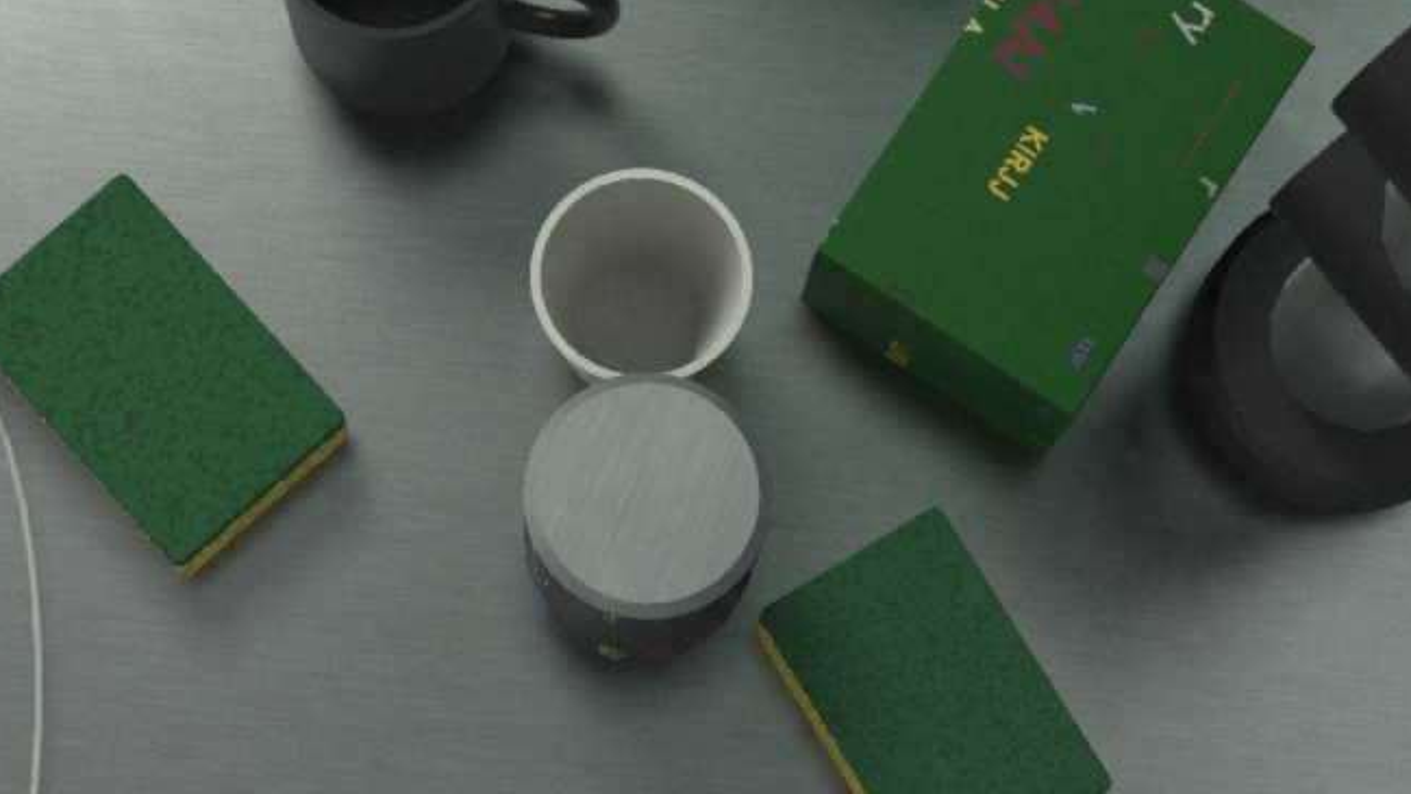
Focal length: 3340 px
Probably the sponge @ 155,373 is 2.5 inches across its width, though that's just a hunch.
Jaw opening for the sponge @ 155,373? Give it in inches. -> approx. 2.8 inches
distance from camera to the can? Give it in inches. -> approx. 38.7 inches
